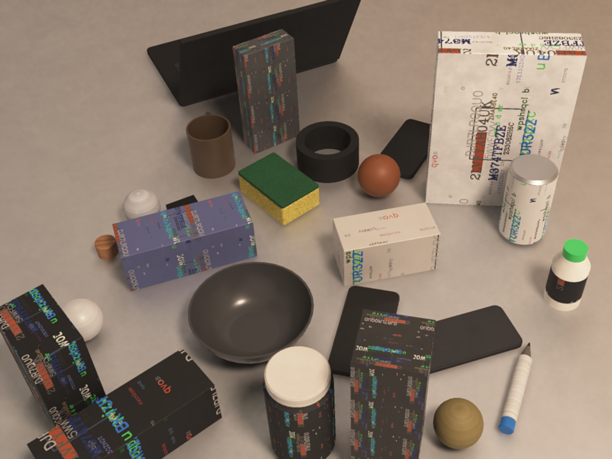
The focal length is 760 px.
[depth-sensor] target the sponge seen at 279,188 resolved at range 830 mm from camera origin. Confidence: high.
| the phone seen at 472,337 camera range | 701 mm. |
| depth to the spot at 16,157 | 939 mm. |
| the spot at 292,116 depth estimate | 919 mm. |
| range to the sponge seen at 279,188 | 830 mm. |
